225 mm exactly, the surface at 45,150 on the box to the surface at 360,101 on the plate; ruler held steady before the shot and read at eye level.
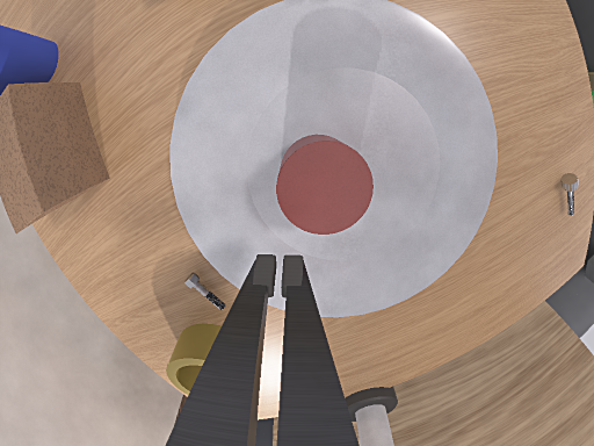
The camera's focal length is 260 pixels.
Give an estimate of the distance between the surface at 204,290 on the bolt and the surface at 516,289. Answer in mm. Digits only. 377
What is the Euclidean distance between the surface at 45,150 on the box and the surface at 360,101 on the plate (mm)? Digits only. 225
